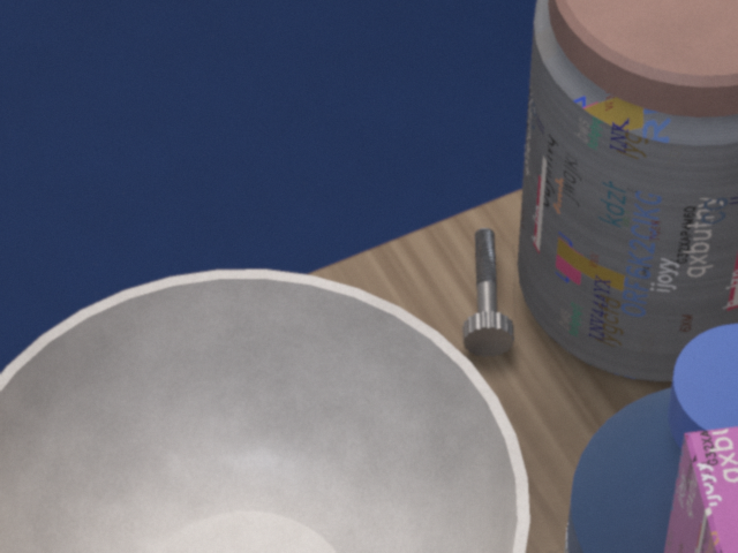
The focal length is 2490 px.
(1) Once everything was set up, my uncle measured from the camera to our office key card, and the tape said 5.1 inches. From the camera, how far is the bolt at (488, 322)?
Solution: 27.5 inches.
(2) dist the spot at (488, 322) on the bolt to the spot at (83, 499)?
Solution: 4.9 inches.
